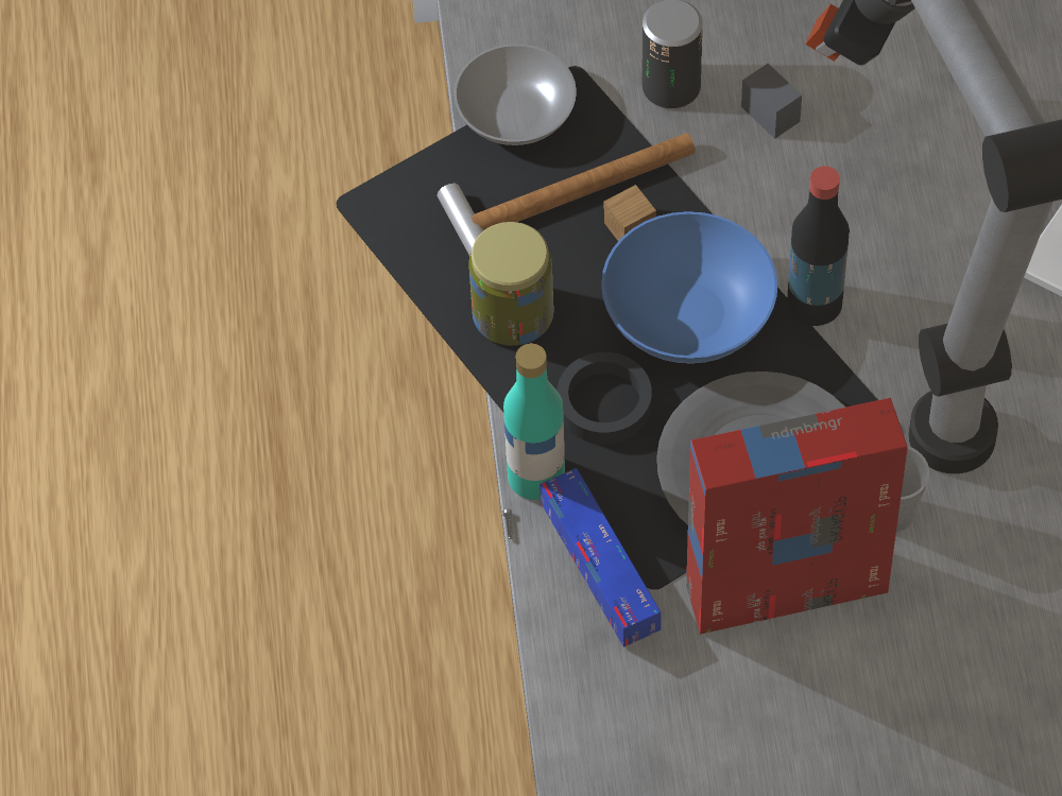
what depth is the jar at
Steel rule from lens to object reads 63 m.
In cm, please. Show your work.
63 m can't be right, so I'll go by the picture.
Real size ≈ 13.6 cm
Edge pixels: (508, 222), (514, 345)
Size in the image = √((514 - 508)² + (345 - 222)²) = 123 px
Focal length ≈ 3350 px
Depth = focal length × real size / size in the image = 3350 × 13.6 / 123 = 370.4 cm
